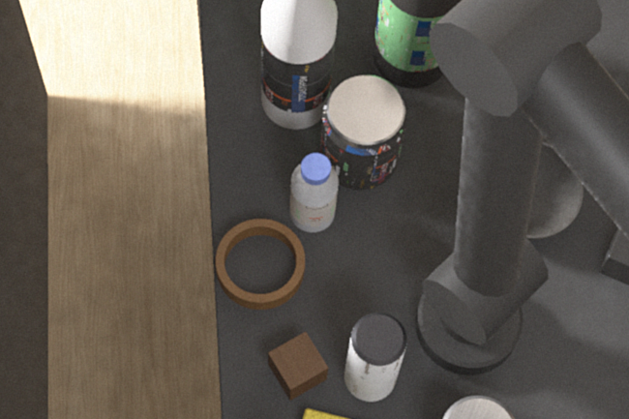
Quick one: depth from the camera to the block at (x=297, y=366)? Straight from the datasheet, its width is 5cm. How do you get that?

Physical size = 5.0 cm (your figure)
Opposite edges: (277, 378), (318, 353)
Size in the image = √((318 - 277)² + (378 - 353)²) = 48 px
Focal length ≈ 1410 px
Distance = focal length × physical size / size in the image = 1410 × 5.0 / 48 = 146.9 cm
